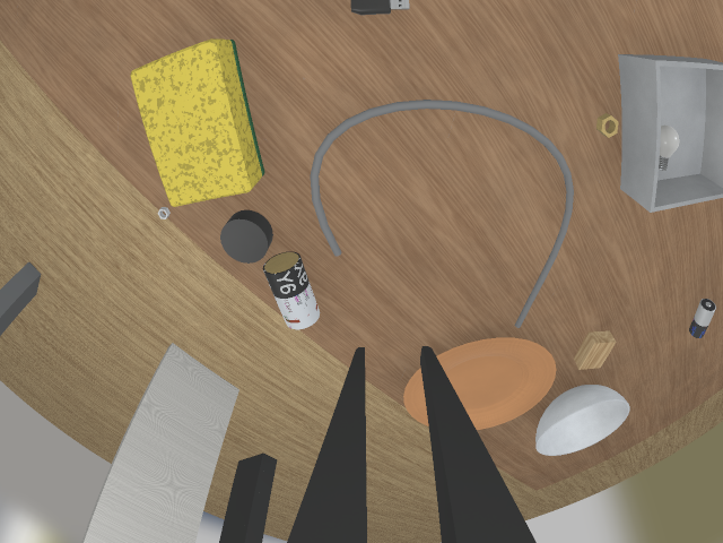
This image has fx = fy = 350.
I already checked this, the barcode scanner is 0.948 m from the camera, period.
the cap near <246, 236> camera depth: 0.271 m
